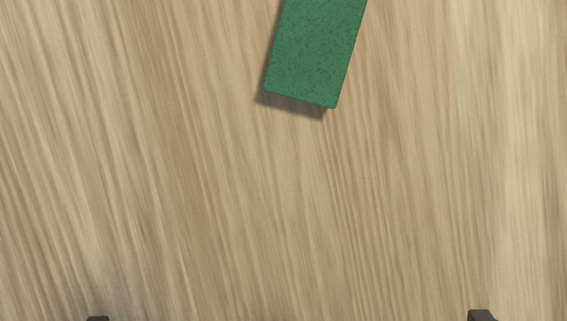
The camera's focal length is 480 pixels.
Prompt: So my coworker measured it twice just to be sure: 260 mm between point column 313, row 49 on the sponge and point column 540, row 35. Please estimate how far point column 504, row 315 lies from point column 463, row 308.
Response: 55 mm

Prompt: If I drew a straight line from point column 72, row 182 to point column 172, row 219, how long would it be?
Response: Straight line: 125 mm.

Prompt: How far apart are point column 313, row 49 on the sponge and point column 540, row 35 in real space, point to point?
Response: 260 mm

